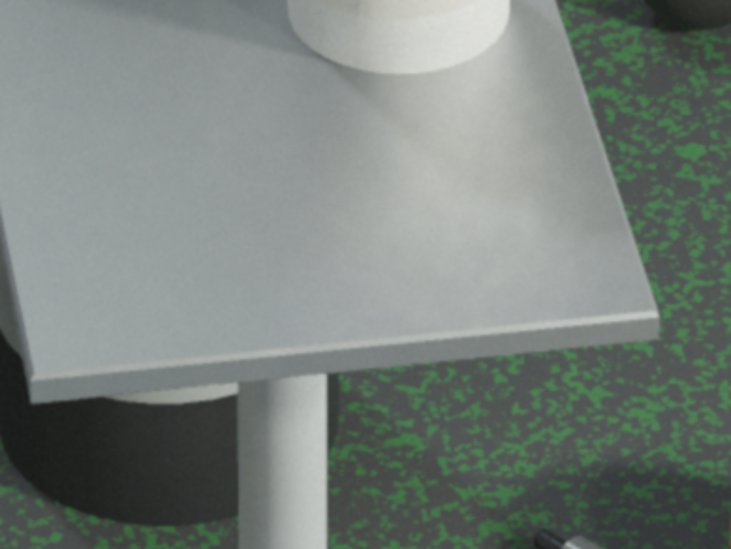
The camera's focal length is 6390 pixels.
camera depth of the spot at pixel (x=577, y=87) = 1.42 m
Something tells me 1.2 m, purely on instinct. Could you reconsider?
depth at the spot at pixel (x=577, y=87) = 1.42 m
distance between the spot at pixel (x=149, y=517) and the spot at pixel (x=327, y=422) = 0.05 m
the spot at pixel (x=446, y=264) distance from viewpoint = 1.37 m
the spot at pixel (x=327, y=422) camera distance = 1.63 m
